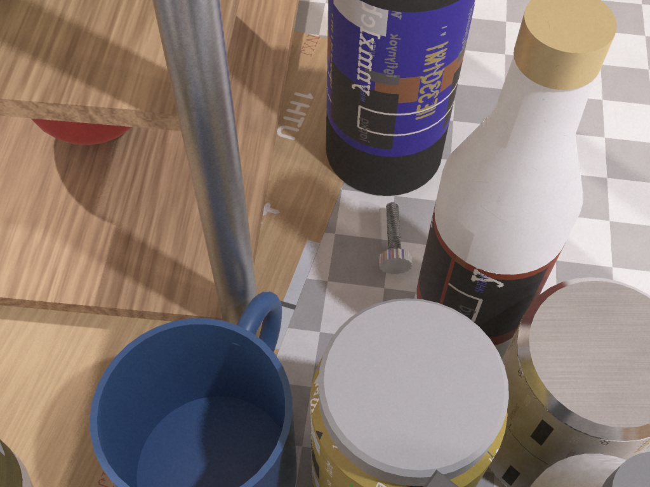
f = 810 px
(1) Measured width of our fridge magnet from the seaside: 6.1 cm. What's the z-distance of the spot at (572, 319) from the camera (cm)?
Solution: 34.2 centimetres
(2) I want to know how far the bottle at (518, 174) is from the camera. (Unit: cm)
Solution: 30.7 centimetres
